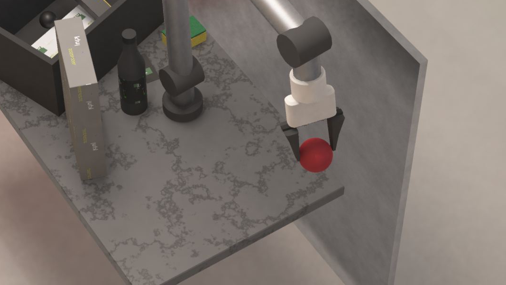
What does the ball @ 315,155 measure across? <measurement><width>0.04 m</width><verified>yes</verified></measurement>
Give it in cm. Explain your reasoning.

Actual span ≈ 4.0 cm (as stated)
Answer: 4.0 cm
